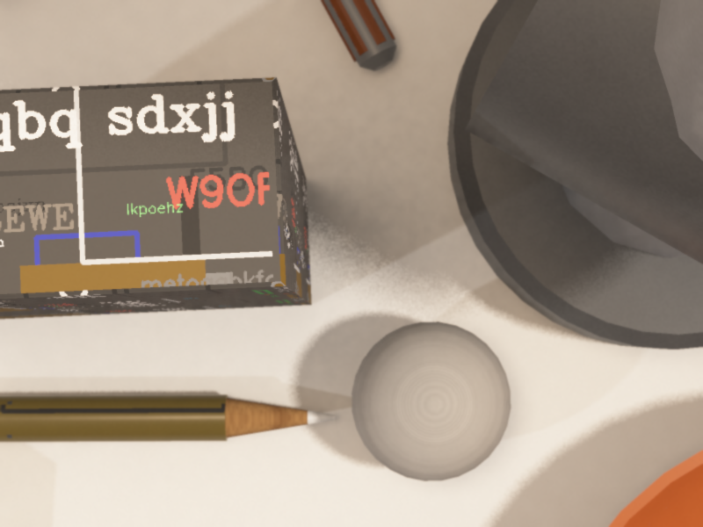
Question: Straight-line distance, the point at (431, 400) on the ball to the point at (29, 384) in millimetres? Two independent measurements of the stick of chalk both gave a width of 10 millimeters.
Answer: 119 millimeters

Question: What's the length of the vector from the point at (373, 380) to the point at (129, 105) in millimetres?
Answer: 161 millimeters

